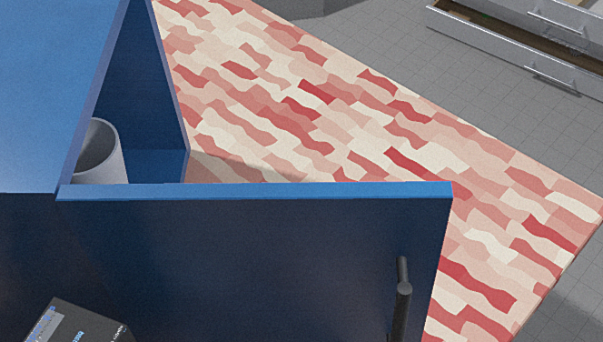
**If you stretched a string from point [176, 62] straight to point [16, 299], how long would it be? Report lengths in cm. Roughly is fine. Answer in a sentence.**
Between point [176, 62] and point [16, 299], the distance is 47 centimeters.

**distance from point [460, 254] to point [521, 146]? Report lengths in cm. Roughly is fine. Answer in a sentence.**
Going straight from point [460, 254] to point [521, 146] covers 100 centimeters.

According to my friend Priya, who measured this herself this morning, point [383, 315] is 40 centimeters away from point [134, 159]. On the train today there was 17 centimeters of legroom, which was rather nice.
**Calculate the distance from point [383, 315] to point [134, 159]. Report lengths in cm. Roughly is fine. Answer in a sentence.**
From point [383, 315] to point [134, 159] it is 40 centimeters.

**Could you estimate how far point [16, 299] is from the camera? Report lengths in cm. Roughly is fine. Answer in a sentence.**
Seen from the camera, point [16, 299] lies at a depth of 58 centimeters.

